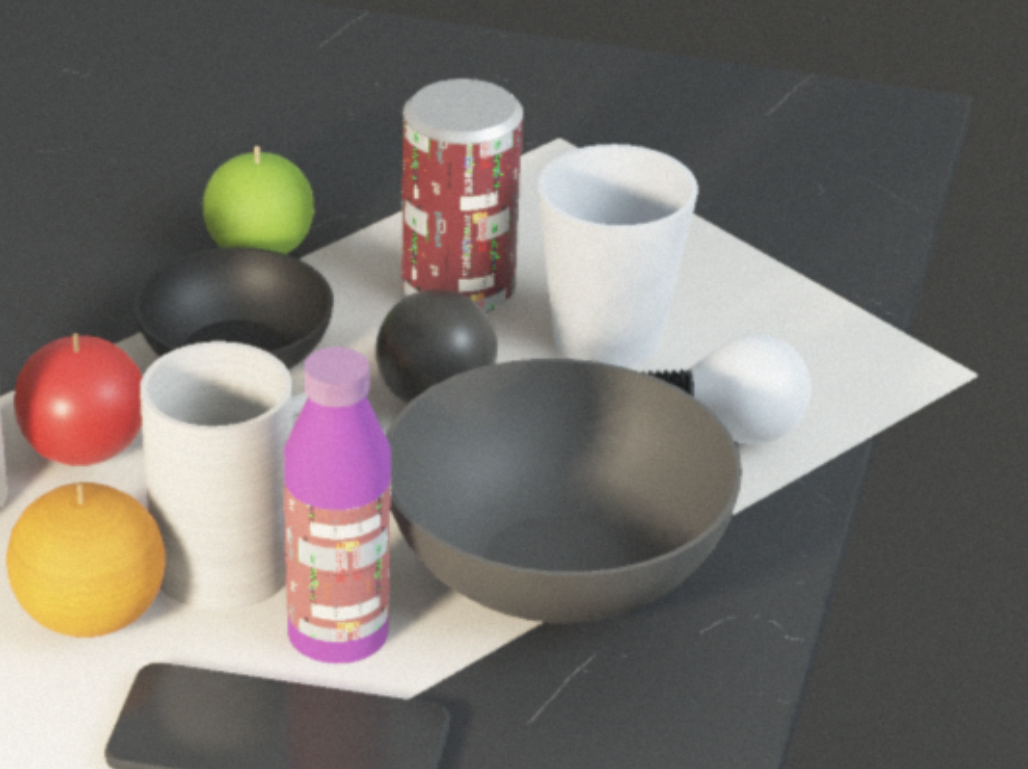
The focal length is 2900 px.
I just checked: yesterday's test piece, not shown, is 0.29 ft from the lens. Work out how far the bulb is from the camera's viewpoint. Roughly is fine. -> 5 ft.
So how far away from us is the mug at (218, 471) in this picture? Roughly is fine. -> 5 ft.
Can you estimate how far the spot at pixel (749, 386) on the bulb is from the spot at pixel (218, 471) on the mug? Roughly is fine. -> 1 ft.
